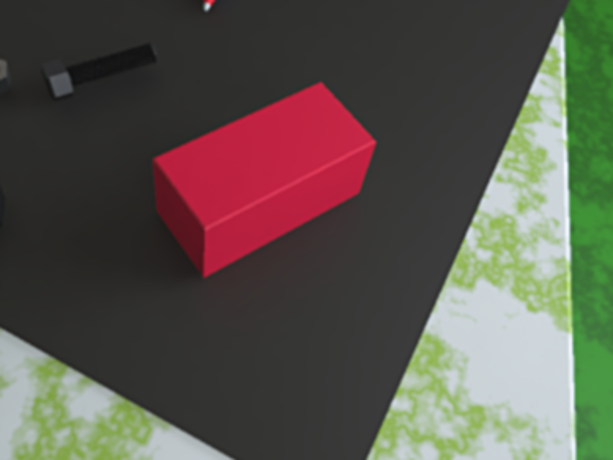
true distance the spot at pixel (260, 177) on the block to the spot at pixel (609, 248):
1034mm.
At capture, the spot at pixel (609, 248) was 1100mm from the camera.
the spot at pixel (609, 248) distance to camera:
1100mm.
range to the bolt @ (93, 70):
249mm.
